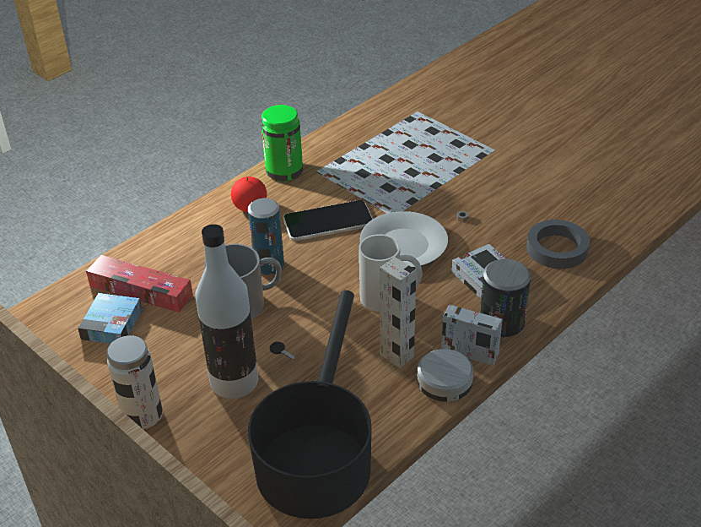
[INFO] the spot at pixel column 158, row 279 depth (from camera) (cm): 172
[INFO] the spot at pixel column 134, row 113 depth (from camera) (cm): 335
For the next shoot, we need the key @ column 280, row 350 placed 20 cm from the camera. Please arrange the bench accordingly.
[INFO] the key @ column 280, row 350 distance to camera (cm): 164
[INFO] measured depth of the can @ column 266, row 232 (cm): 171
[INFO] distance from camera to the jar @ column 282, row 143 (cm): 192
